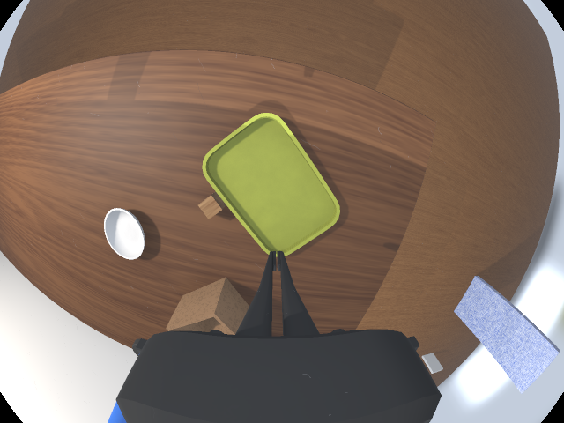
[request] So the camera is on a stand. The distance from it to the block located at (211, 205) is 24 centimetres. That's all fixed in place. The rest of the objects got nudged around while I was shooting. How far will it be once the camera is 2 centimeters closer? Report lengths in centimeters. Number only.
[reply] 22
